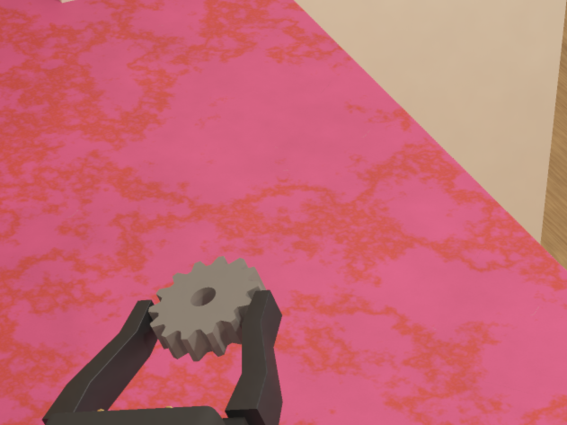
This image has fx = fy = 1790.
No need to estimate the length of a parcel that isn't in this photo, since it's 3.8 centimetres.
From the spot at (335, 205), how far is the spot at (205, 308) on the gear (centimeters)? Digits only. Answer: 33.5
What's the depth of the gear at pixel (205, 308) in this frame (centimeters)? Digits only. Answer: 82.7
